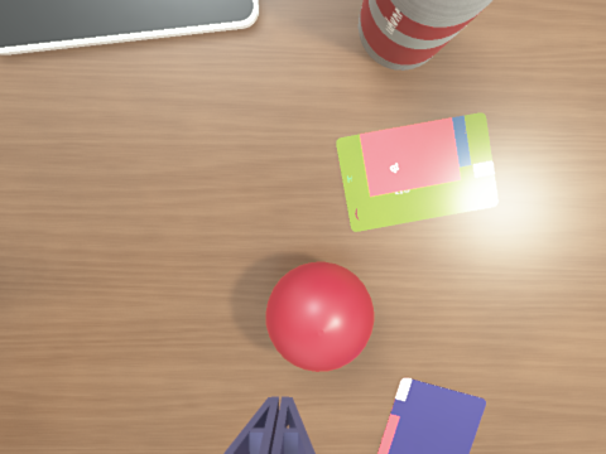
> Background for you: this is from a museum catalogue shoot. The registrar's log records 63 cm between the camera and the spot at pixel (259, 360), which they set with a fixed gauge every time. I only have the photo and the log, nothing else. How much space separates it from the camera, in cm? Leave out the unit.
63
